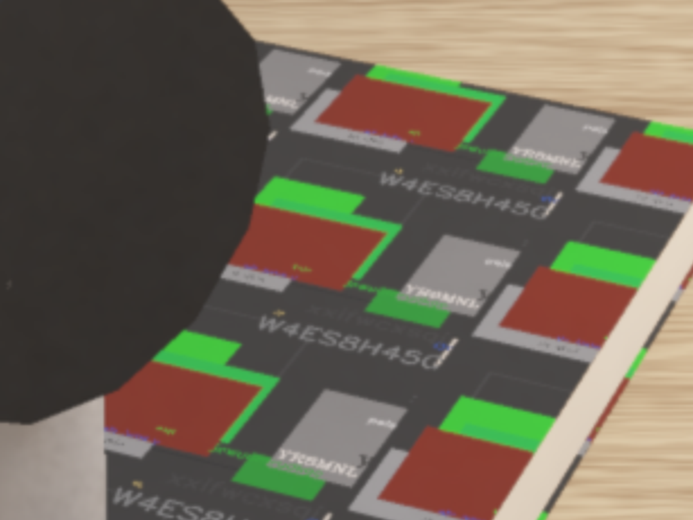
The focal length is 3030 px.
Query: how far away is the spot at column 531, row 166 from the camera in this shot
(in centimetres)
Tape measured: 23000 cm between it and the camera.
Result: 23000 cm can't be right. It looks like about 74.7 cm.
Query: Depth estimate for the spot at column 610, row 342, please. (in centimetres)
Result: 68.8 cm.
